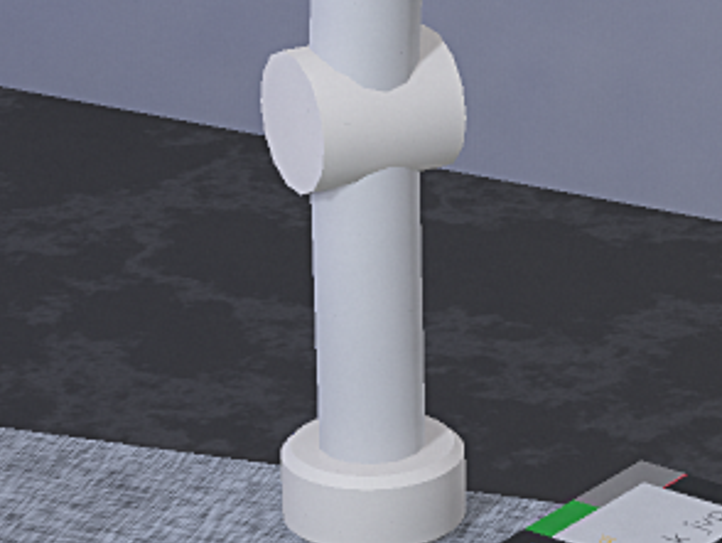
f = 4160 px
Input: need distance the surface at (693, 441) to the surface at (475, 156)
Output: About 0.74 meters.
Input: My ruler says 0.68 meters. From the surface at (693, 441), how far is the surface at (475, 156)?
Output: 0.68 meters.
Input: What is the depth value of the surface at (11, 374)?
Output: About 3.73 meters.
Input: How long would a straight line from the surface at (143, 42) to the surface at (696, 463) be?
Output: About 1.04 meters.
